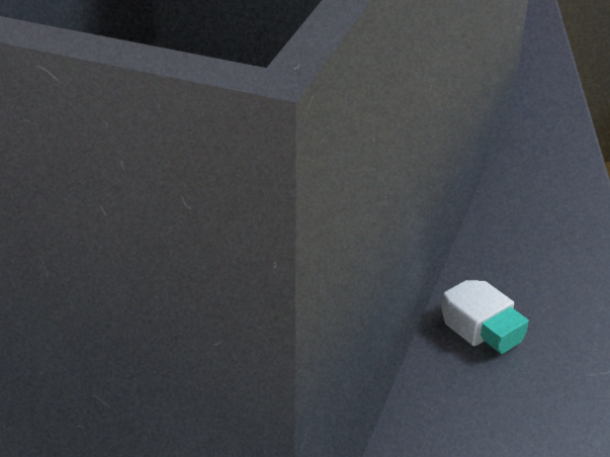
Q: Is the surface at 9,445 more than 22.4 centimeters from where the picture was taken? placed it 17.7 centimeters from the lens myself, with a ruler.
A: No
